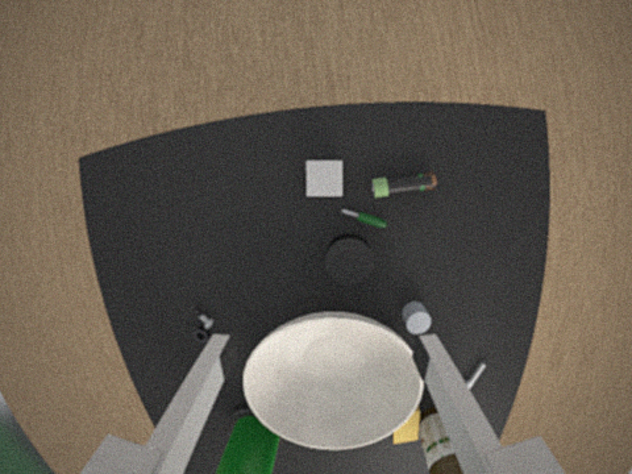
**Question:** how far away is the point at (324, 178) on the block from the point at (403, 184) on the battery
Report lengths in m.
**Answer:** 0.079

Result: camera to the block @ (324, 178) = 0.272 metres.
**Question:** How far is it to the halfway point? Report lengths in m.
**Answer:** 0.136

